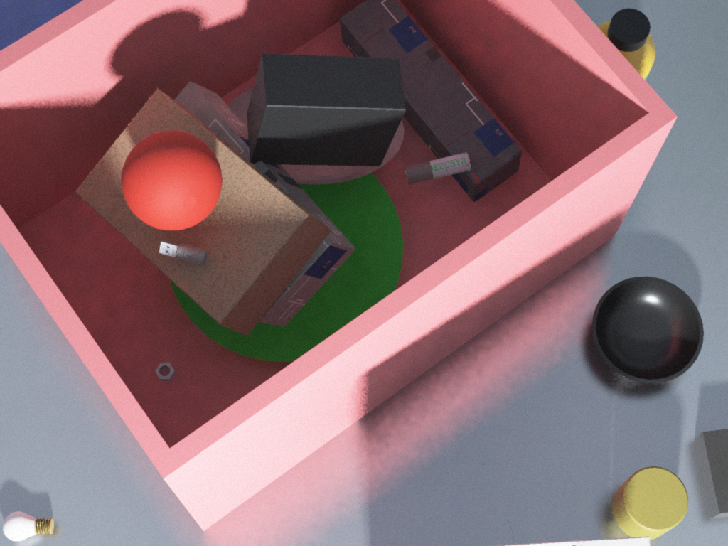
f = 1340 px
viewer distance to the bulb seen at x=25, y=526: 98.1 cm
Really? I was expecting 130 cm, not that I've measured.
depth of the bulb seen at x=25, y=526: 98.1 cm
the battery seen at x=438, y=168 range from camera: 103.6 cm
